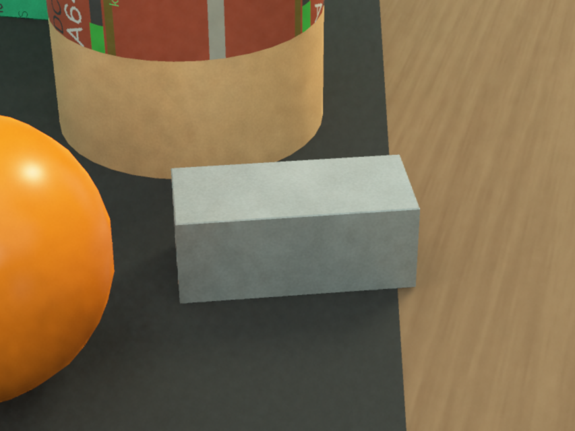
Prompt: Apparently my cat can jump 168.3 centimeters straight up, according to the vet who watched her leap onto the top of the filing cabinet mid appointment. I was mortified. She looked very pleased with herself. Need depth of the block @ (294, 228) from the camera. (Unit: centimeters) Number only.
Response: 34.2

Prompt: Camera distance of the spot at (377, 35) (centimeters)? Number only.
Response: 49.6

